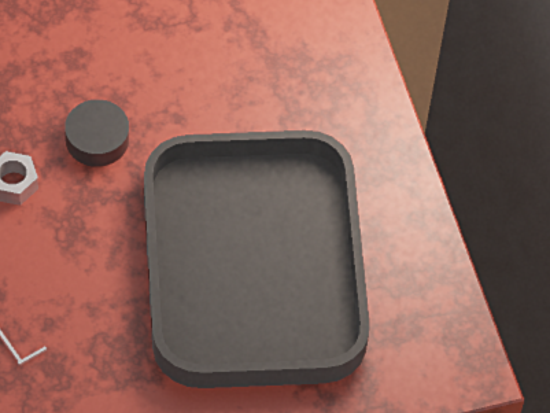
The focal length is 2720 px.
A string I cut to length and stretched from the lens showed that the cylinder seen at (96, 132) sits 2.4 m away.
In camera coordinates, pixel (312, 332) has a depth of 2.3 m.
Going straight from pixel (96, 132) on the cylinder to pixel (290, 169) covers 0.2 m.
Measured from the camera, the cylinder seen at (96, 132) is 2.4 m away.
